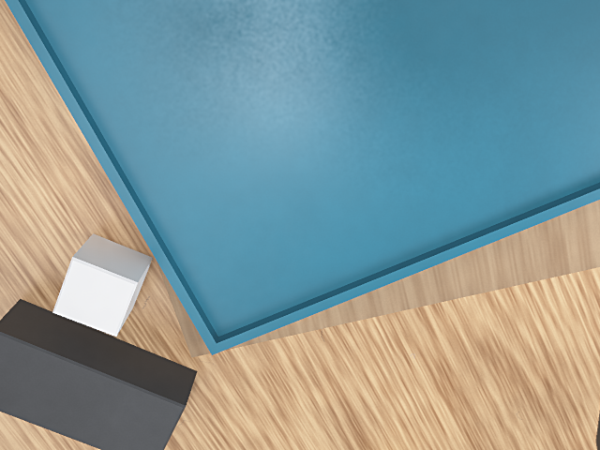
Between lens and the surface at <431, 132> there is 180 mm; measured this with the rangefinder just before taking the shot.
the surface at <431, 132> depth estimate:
180 mm
